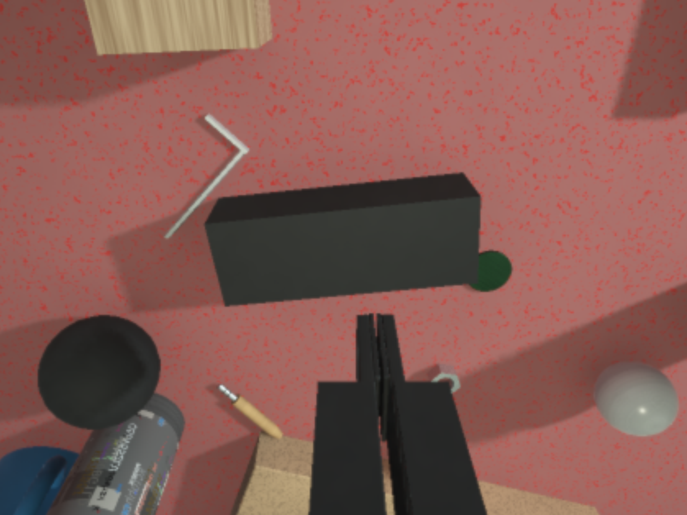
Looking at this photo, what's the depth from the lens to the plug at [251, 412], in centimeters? Looks like 29.2 centimeters.
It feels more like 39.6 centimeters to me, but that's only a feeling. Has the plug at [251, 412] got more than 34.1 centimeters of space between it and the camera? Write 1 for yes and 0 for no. 0
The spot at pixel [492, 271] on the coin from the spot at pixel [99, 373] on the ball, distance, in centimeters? They're about 19.7 centimeters apart.
